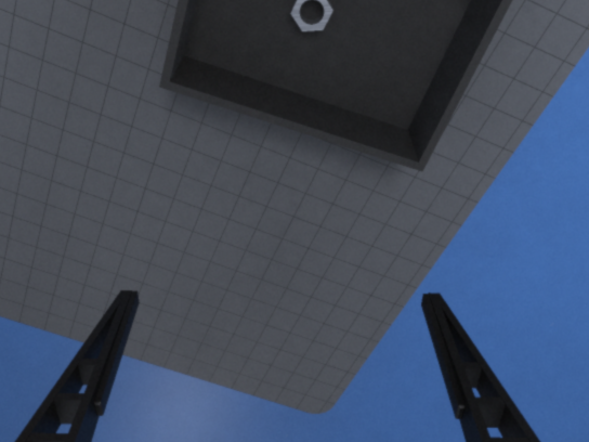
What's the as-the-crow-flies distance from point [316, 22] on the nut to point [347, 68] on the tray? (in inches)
roughly 1.3 inches

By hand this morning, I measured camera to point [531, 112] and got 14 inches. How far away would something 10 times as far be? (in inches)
It works out to 140 inches.

